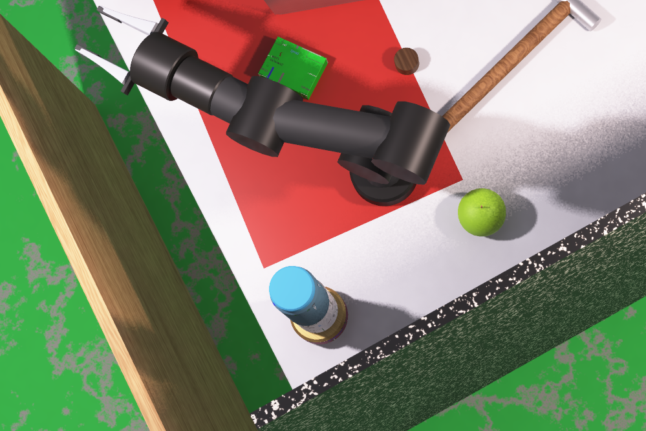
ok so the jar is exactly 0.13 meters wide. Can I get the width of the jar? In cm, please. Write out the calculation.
Real size ≈ 13.0 cm (given)
So the width is 13.0 cm.
